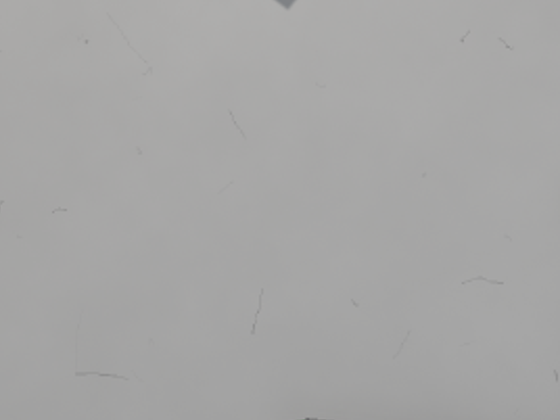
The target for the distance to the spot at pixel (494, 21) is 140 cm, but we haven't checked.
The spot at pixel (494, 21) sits 41.5 cm from the camera.
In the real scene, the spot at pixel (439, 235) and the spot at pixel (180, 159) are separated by 12.7 cm, point to point.
